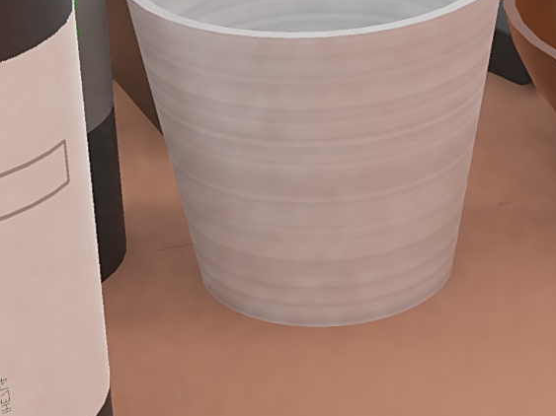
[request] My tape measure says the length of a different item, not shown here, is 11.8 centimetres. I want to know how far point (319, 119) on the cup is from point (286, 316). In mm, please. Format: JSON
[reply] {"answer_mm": 56}
